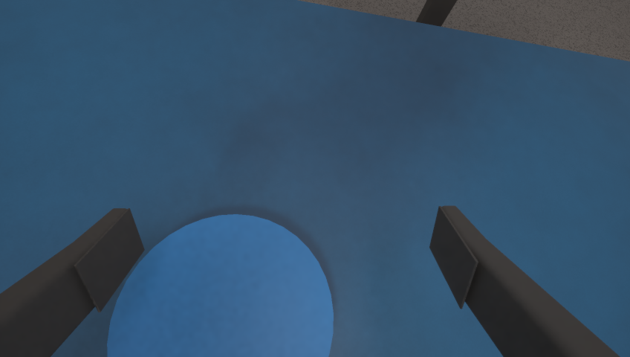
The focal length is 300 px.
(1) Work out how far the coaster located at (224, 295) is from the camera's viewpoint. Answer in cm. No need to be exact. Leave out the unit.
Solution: 14
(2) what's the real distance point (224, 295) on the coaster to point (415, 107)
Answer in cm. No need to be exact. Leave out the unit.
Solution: 17
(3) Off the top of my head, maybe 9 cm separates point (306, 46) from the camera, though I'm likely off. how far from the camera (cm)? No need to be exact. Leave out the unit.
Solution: 22
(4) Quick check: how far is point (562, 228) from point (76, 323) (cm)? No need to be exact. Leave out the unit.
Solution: 25
